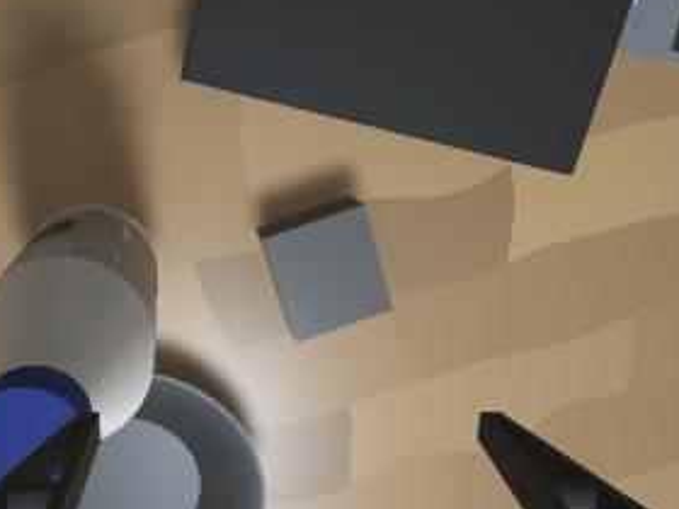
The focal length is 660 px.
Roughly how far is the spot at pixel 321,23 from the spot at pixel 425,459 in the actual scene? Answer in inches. 9.4 in
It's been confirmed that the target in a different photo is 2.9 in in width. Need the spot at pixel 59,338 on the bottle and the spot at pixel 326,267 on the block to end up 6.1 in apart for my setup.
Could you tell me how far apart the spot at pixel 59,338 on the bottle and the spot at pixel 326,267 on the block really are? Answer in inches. 6 in
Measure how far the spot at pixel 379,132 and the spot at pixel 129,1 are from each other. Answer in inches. 5.1 in
